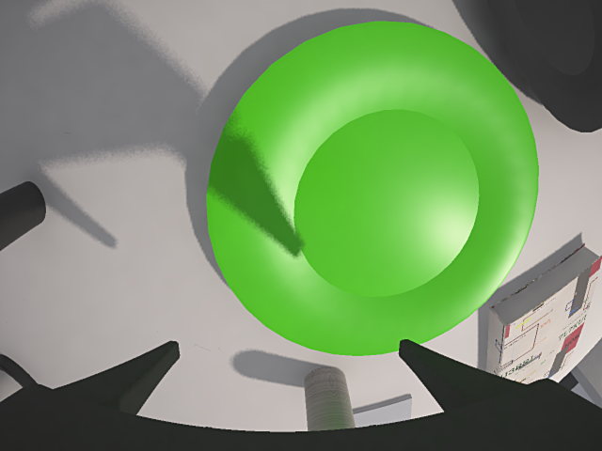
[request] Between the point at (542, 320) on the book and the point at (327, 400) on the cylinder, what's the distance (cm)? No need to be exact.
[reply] 19
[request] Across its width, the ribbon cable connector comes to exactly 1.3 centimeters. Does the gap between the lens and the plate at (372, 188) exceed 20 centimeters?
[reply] no
